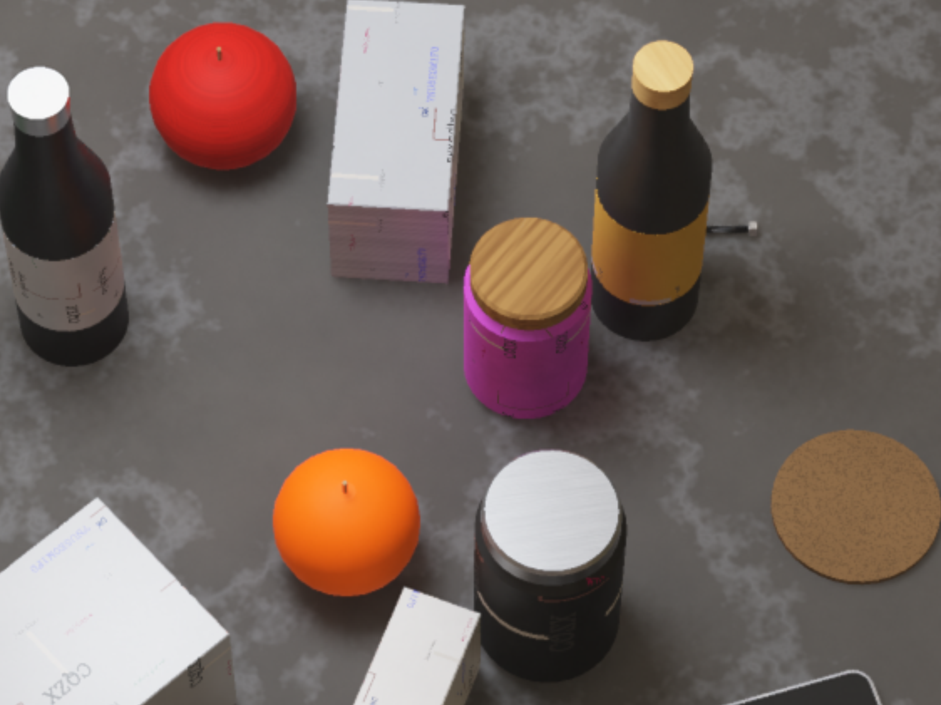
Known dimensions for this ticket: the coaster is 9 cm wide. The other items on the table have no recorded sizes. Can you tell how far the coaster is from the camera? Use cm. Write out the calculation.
Physical span = 9.0 cm (from the question)
Opposite edges: (771, 507), (940, 507)
Span in pixels = 940 − 771 = 169 px
Focal length ≈ 4070 px
Depth = focal length × physical span / span in pixels = 4070 × 9.0 / 169 = 216.7 cm
